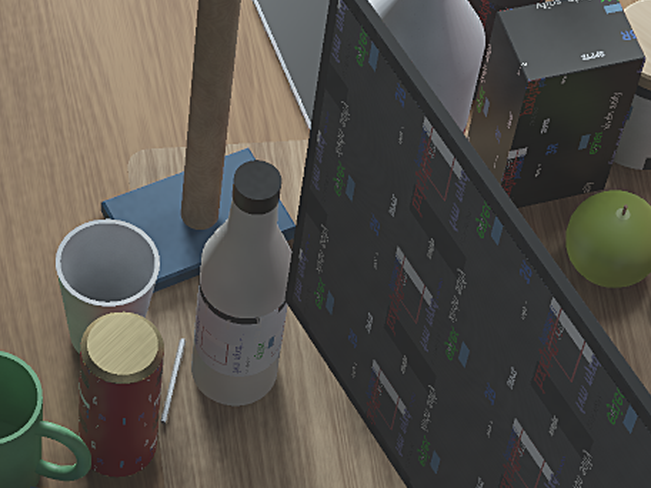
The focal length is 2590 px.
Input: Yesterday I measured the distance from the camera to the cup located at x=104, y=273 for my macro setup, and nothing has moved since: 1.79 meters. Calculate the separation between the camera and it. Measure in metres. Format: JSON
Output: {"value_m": 1.79}
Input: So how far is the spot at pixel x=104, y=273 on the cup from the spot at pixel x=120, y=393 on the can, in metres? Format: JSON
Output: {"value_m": 0.16}
